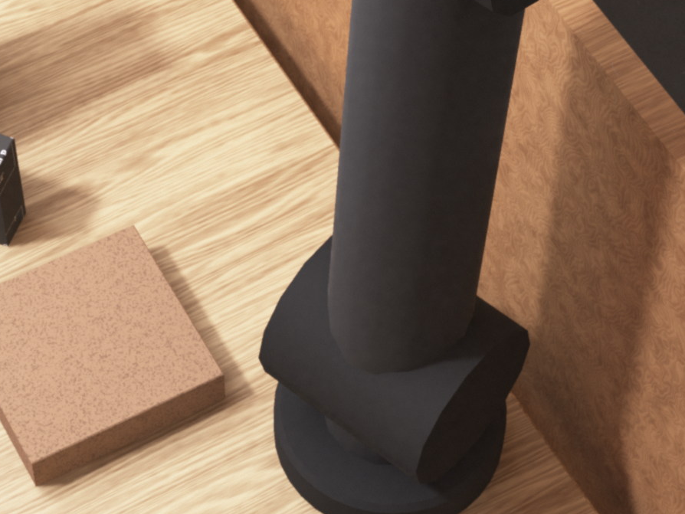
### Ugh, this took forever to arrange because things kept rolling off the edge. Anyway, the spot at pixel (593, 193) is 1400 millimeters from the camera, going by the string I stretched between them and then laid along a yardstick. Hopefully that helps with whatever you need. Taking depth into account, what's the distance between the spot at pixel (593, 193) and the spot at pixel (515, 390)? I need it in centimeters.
29 cm

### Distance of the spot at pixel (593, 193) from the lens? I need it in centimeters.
140 cm

